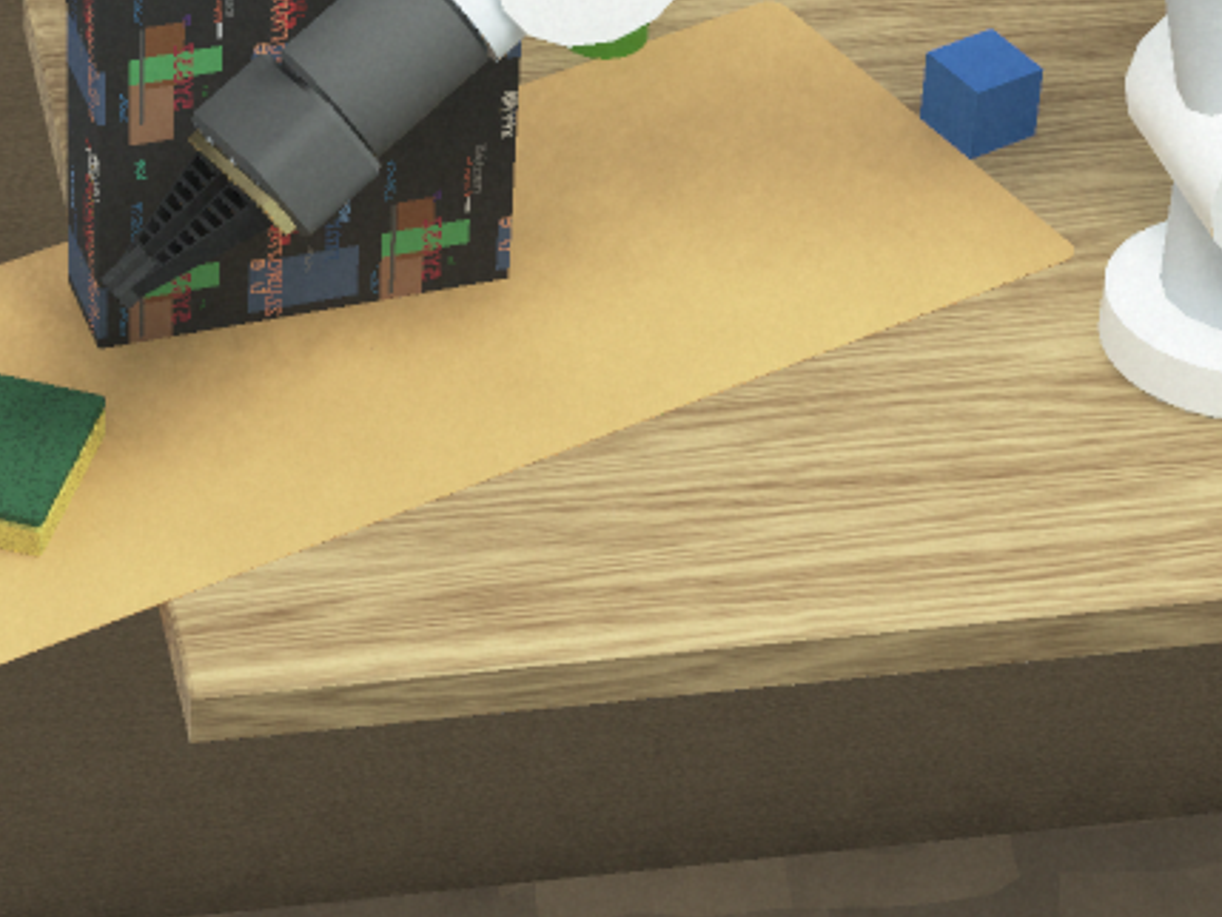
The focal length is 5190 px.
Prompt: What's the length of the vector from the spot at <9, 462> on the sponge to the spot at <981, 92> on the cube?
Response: About 0.54 meters

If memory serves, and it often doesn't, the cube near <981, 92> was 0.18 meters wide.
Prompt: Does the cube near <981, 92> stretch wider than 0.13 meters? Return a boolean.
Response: False

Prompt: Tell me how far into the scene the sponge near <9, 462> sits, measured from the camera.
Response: About 2.35 meters

